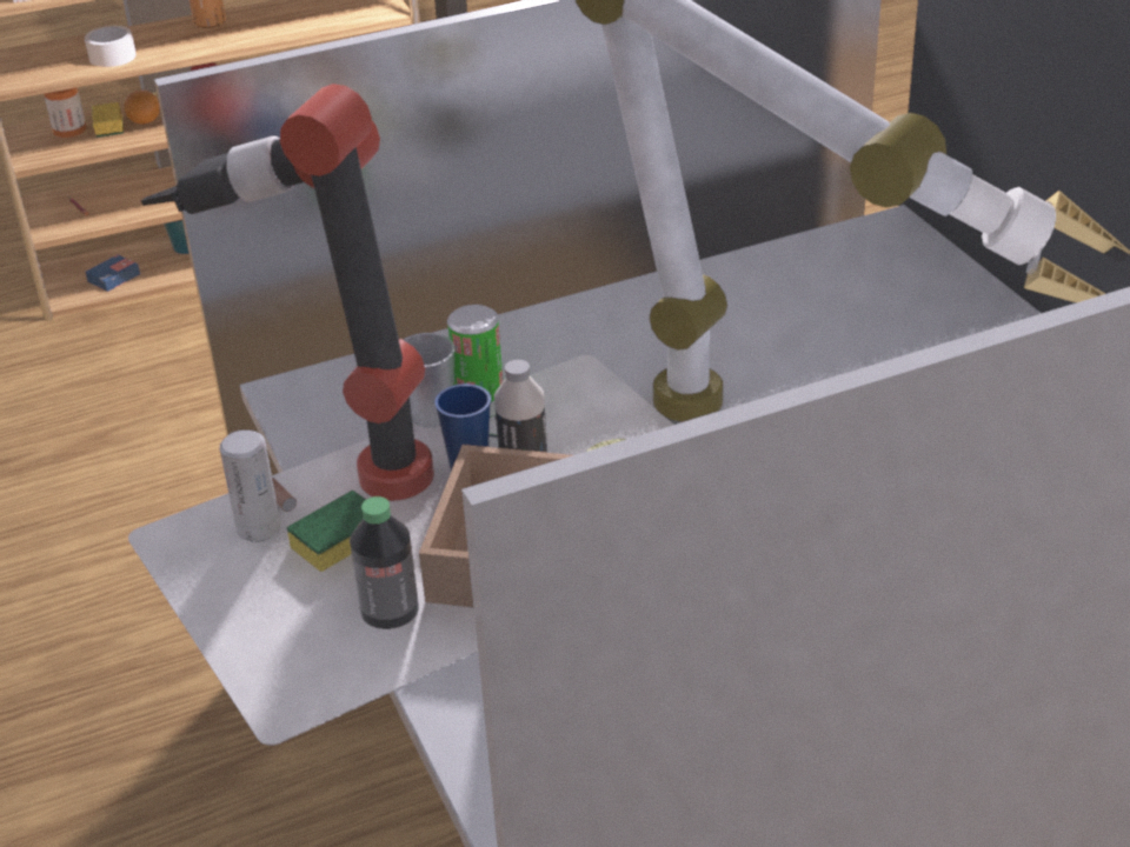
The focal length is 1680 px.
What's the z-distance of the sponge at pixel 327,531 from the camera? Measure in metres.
1.97 m

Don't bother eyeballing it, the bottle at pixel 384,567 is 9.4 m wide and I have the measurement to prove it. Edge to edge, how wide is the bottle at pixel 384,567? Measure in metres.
That 9.4 m doesn't fit this picture. I'd estimate 0.06 m.

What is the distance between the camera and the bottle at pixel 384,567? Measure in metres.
1.83 m

